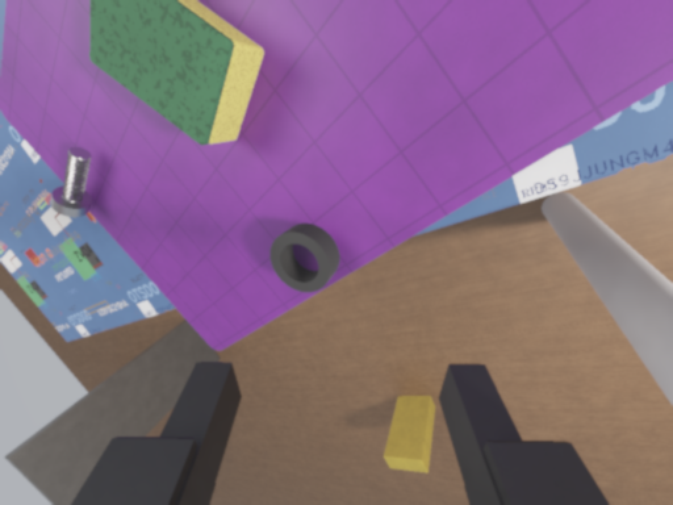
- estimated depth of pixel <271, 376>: 191.1cm
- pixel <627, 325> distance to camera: 43cm
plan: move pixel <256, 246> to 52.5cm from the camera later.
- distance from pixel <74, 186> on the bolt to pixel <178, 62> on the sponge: 19.9cm
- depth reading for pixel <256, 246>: 25cm
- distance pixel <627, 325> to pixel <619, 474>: 139.3cm
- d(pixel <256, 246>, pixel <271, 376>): 188.4cm
